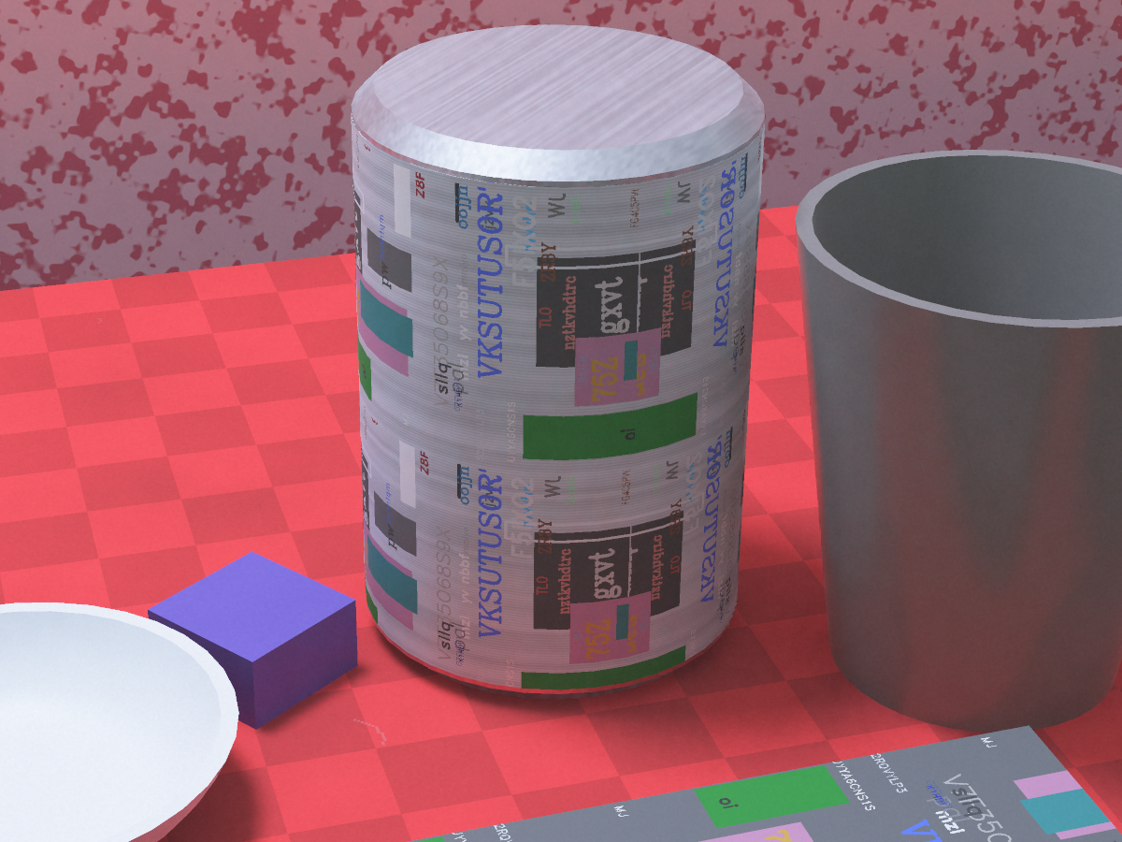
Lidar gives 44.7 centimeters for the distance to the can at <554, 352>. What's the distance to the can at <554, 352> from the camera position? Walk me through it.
Depth ≈ 44.7 cm (as stated)
So the depth is 44.7 cm.
